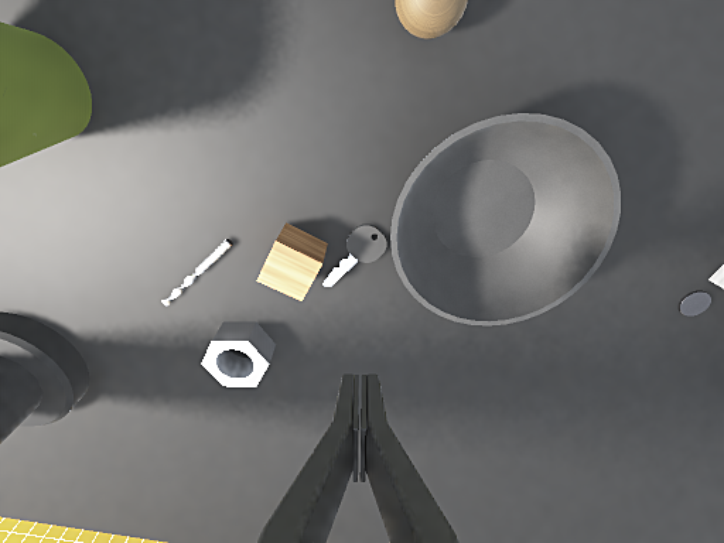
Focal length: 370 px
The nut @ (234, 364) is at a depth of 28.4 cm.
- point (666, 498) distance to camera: 36.9 cm
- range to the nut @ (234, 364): 28.4 cm
